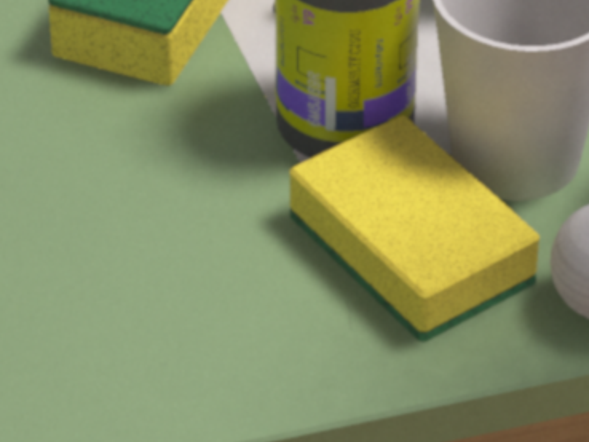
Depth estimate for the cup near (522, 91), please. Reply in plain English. Around 1.32 m.
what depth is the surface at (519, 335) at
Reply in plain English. Looks like 1.31 m.
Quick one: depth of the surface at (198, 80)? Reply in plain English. I'd estimate 1.45 m.
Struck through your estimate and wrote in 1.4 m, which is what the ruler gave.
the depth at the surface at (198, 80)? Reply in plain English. It's 1.4 m.
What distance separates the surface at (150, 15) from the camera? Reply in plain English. 1.37 m from the camera.
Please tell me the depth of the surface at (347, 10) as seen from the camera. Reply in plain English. 1.29 m.
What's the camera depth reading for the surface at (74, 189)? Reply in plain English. The depth is 1.34 m.
